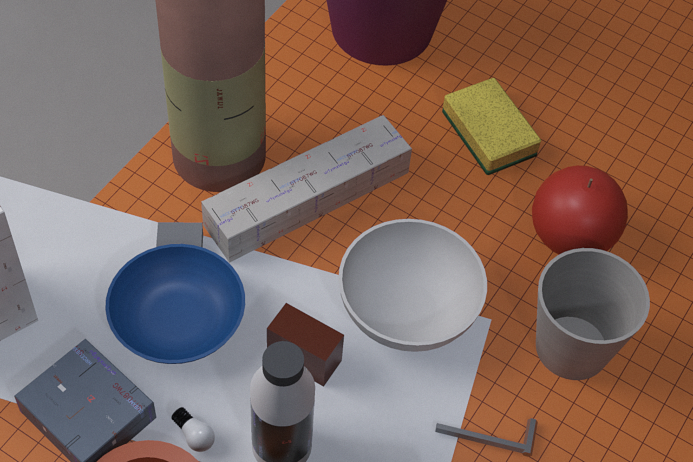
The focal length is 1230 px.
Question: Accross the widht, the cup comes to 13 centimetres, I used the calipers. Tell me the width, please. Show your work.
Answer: Real size ≈ 13.0 cm (given)
Answer: 13.0 cm
